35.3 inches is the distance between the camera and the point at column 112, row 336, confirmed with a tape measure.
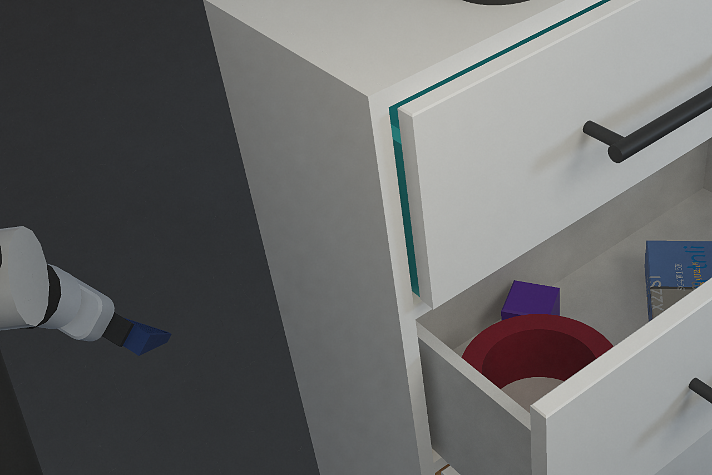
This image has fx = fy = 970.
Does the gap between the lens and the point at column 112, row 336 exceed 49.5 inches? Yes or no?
No.
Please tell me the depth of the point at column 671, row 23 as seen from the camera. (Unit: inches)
23.9
